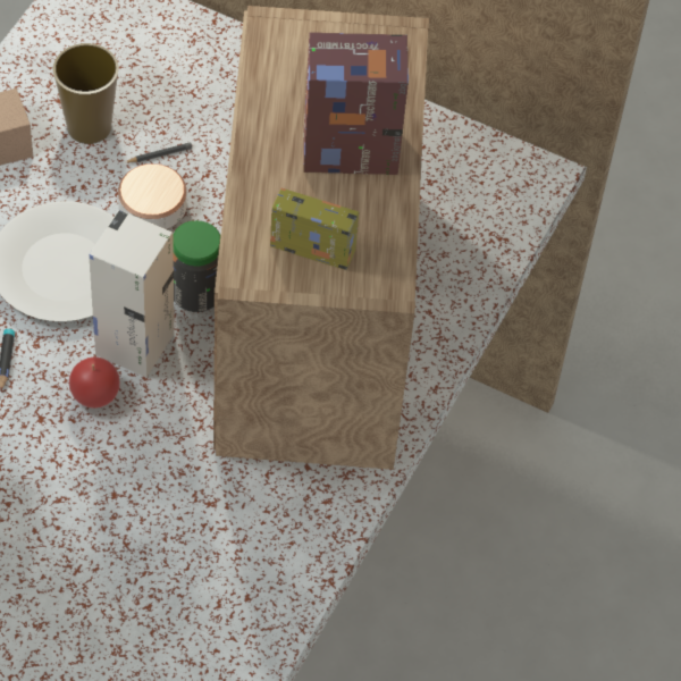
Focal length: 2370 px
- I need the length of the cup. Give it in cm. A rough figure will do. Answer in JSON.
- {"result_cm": 13}
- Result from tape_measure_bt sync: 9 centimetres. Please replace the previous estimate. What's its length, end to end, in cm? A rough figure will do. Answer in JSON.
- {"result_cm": 9}
